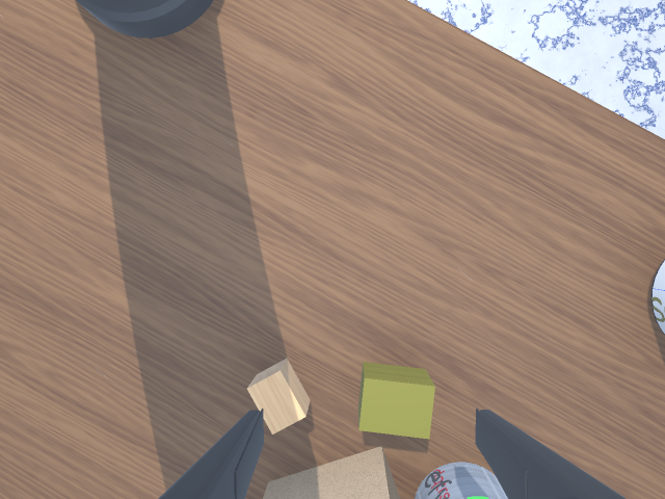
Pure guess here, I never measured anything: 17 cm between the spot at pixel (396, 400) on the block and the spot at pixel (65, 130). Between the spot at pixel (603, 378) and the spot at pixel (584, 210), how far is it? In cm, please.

About 9.3 cm

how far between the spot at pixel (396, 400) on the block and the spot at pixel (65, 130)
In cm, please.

About 23.7 cm

